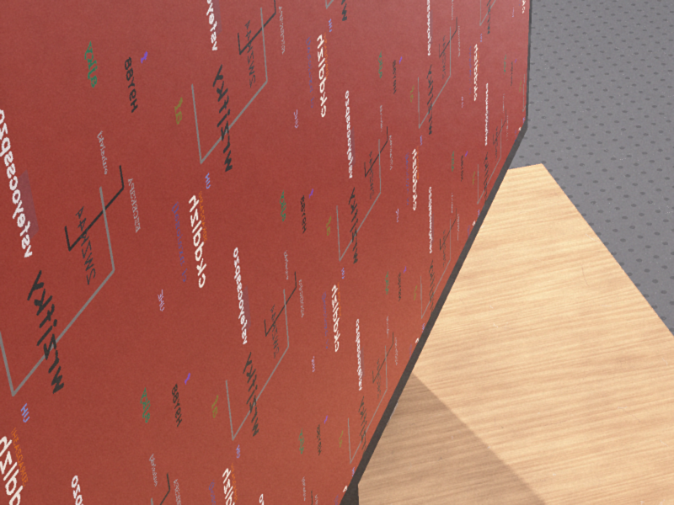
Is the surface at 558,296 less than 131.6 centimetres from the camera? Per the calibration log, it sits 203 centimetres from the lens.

No

